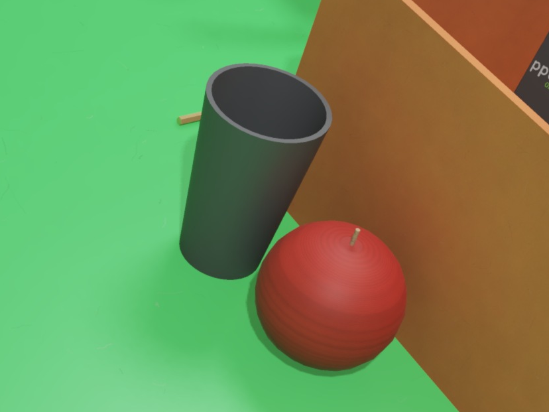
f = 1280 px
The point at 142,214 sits 74.7 cm from the camera.
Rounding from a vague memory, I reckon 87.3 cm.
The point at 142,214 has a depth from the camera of 74.7 cm.
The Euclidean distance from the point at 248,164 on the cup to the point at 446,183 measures 10.4 cm.
